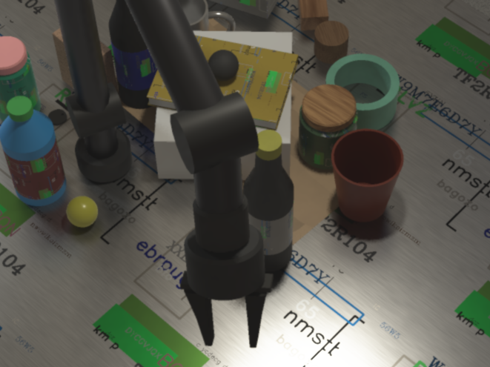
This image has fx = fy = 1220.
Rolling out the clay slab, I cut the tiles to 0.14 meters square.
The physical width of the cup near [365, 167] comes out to 0.09 meters.
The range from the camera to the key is 1.66 meters.
